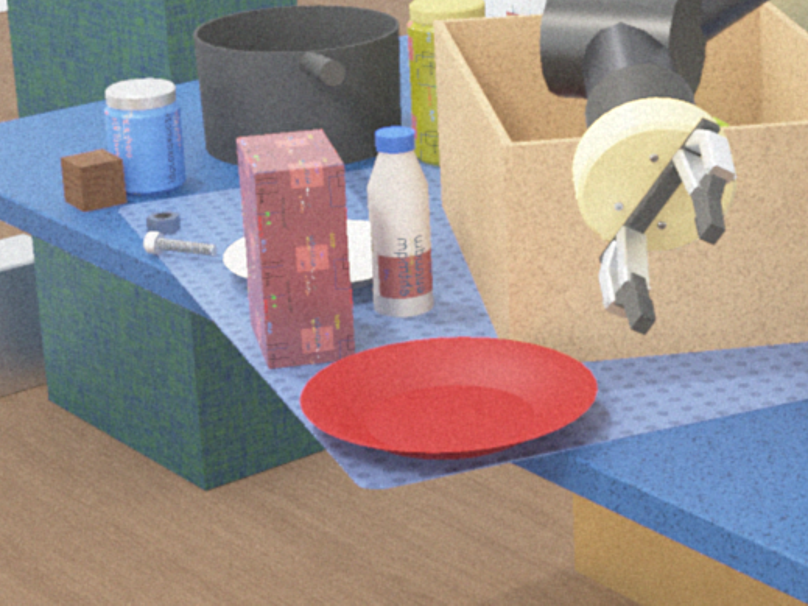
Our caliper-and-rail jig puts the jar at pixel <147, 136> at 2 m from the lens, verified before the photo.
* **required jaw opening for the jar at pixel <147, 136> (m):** 0.06
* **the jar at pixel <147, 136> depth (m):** 2
